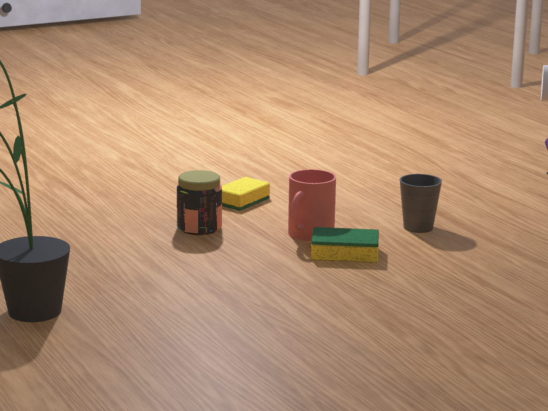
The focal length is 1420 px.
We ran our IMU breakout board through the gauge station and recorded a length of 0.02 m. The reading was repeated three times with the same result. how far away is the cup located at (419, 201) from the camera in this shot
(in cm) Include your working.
Actual size ≈ 10.6 cm
Edge pixels: (420, 174), (420, 232)
Apparent size = 232 − 174 = 58 px
Distance = focal length × actual size / apparent size = 1420 × 10.6 / 58 = 259.5 cm
